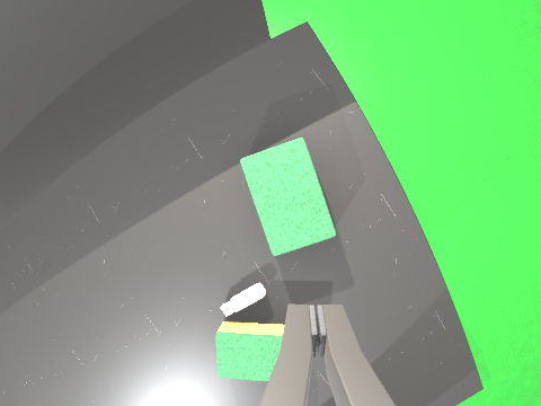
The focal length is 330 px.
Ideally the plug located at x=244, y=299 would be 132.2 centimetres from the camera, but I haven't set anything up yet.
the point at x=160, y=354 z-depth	39 centimetres
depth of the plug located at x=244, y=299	35.7 centimetres
